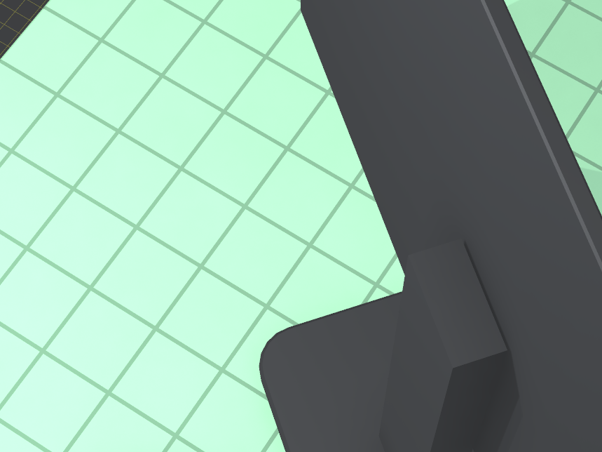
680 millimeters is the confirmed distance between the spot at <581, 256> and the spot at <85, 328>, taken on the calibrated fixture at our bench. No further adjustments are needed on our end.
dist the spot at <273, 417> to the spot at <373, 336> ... 106 millimeters.
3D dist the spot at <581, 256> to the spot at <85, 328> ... 680 millimeters.
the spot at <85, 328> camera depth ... 1356 millimeters.
